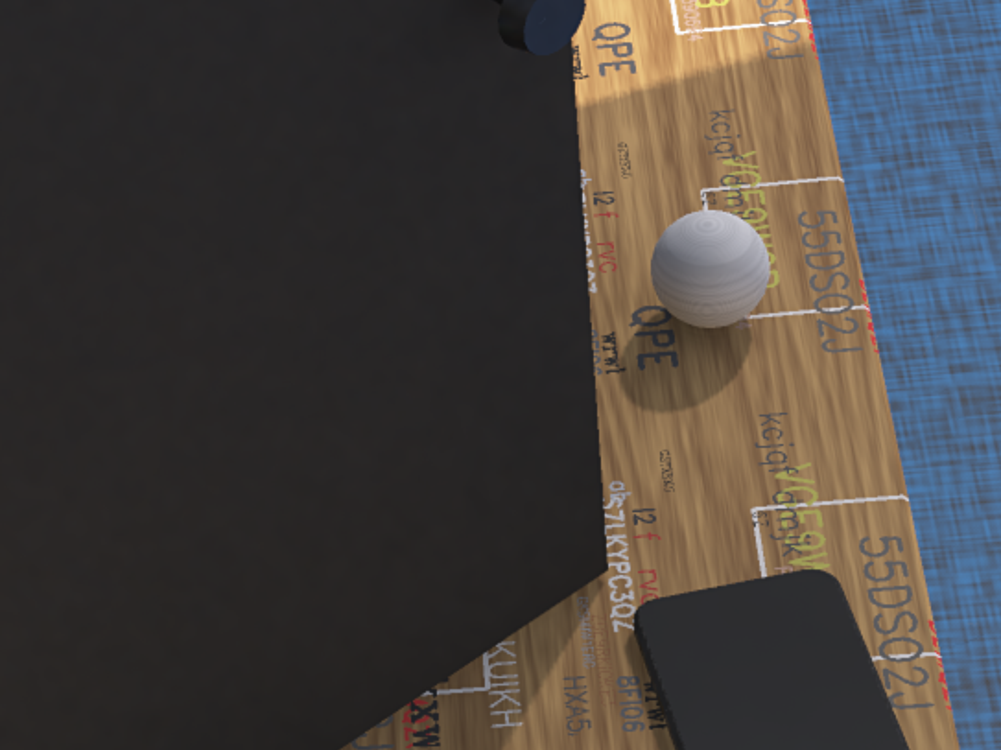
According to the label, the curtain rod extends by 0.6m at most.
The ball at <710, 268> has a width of 0.04m.
